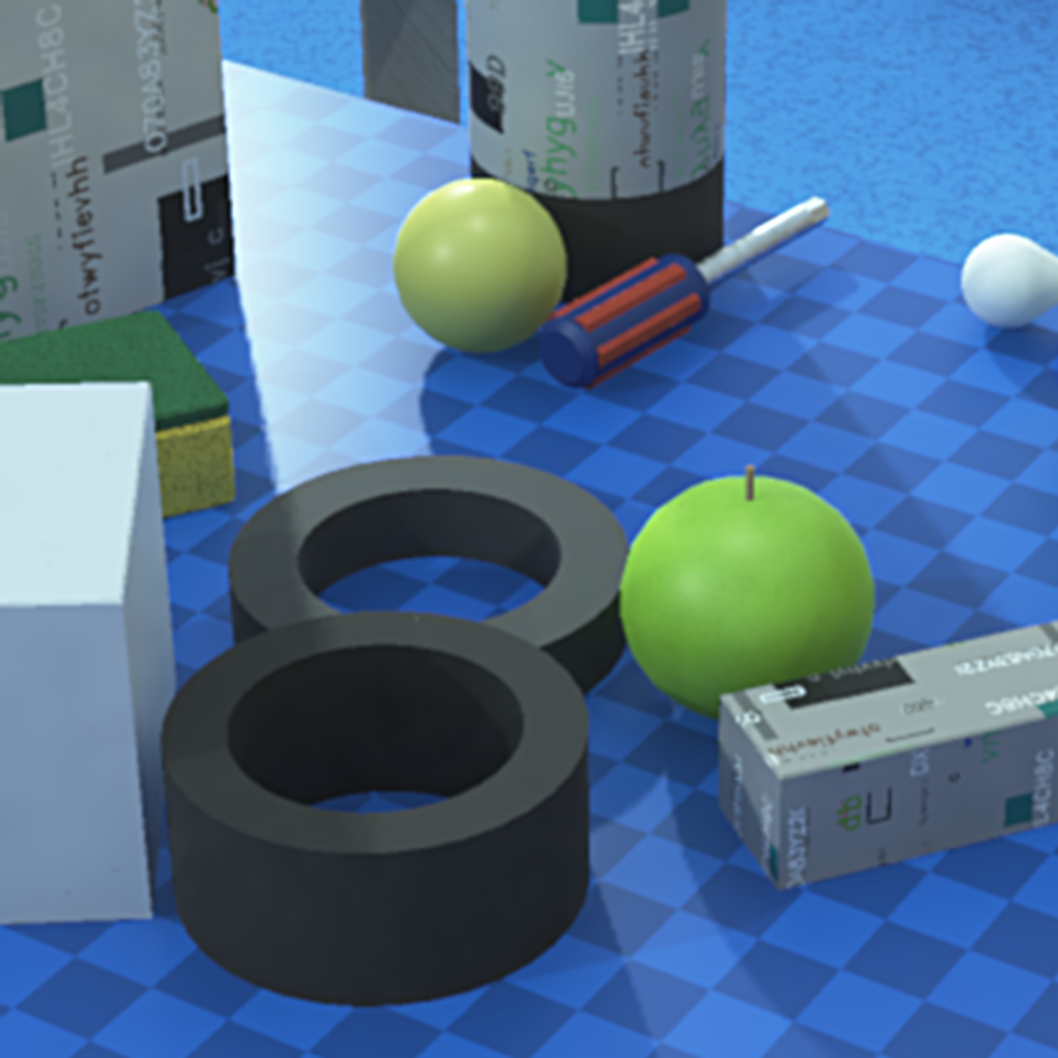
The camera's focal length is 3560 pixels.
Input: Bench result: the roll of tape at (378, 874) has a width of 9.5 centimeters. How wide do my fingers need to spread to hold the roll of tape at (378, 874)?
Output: 9.5 centimeters.
